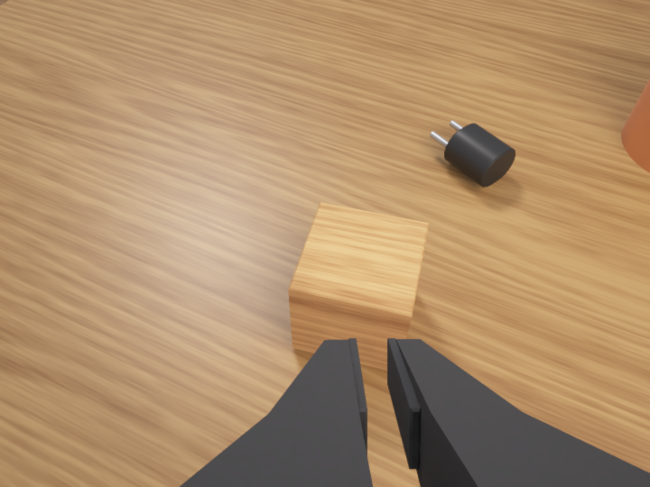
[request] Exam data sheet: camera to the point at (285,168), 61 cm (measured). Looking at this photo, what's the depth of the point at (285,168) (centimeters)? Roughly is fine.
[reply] 61 cm
